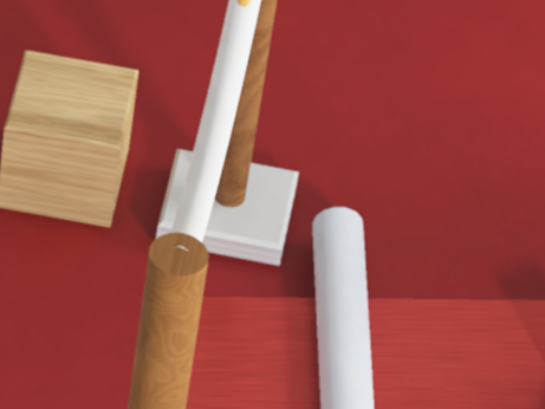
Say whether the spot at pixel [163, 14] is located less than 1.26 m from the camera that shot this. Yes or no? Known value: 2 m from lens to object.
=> no
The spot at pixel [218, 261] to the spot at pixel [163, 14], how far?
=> 0.18 m
